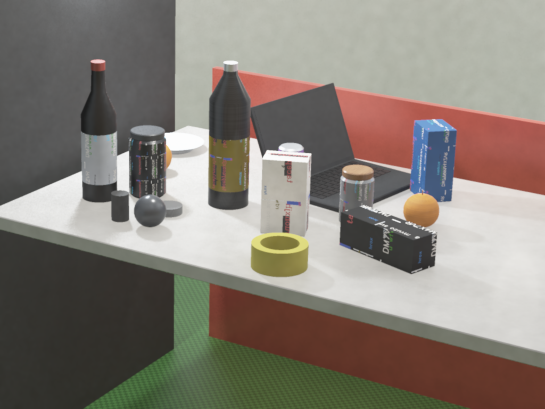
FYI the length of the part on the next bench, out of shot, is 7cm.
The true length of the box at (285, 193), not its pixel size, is 16cm.
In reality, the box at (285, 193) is 10cm wide.
